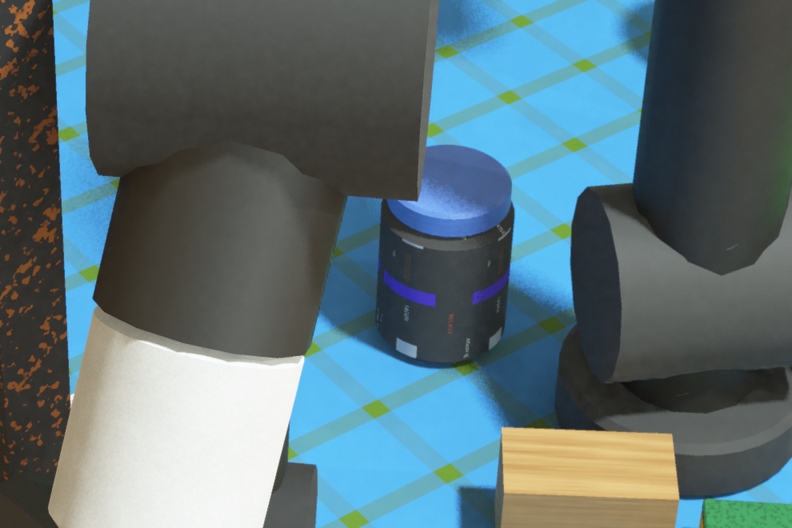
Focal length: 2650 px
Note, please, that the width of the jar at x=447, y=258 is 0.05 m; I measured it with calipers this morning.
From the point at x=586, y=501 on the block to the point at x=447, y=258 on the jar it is 0.12 m.
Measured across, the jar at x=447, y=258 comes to 0.05 m.
